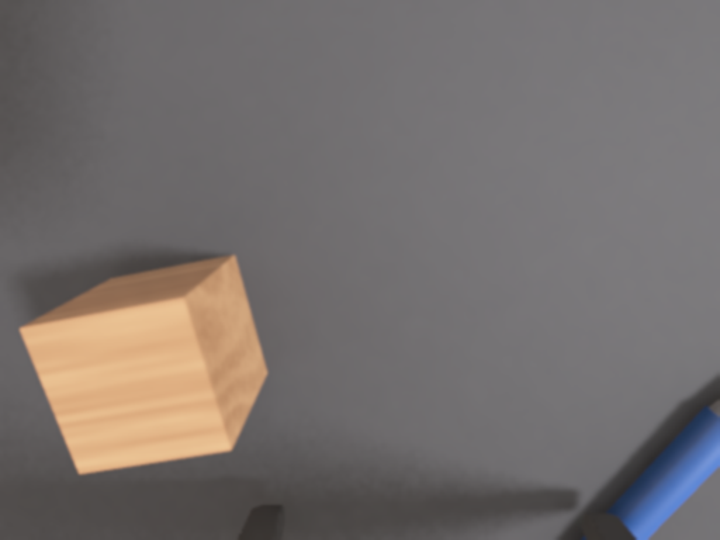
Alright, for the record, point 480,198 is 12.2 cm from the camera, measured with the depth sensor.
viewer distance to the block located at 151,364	9.9 cm
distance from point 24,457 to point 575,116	18.2 cm
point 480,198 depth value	12.2 cm
